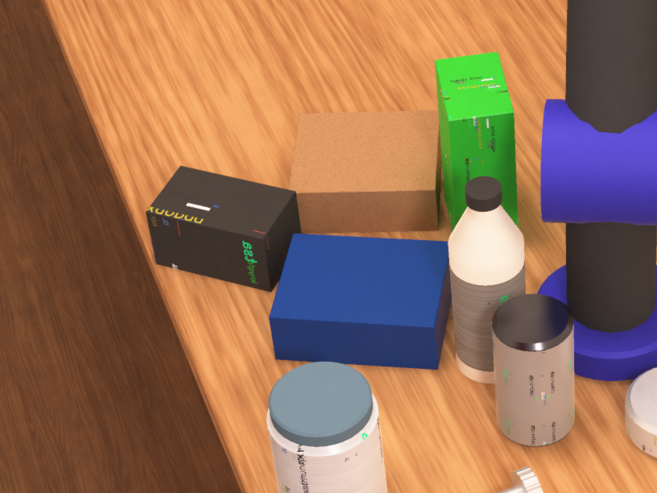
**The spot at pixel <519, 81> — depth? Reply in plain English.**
It's about 2.01 meters away.

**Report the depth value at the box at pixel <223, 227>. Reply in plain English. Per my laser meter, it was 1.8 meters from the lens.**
It's 1.8 meters.

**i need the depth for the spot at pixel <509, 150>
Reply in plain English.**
The depth is 1.76 meters.

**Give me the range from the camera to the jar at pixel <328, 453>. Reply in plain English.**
That's 1.52 meters.

